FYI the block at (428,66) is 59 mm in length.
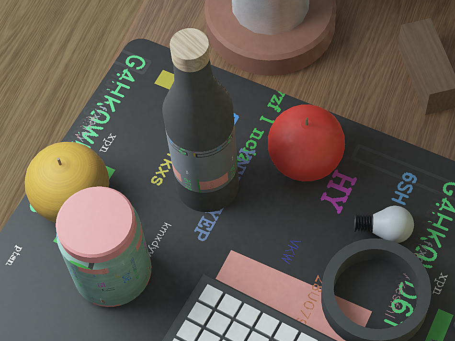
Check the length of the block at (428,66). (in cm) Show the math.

Actual size ≈ 5.9 cm (given)
Answer: 5.9 cm
